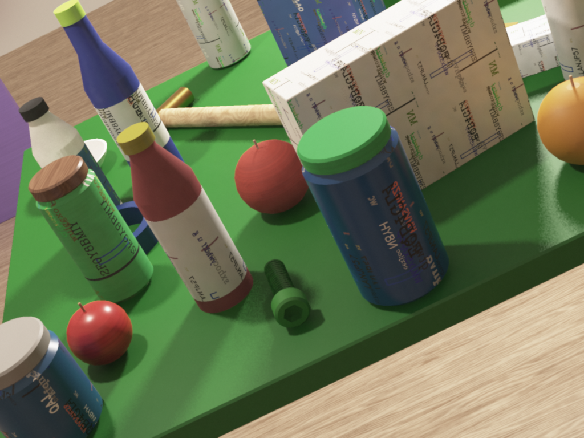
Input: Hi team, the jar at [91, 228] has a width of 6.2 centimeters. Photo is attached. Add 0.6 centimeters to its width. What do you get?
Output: 6.8 centimeters
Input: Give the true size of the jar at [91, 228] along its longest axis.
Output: 15.5 centimeters
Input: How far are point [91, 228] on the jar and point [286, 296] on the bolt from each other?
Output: 22.4 centimeters
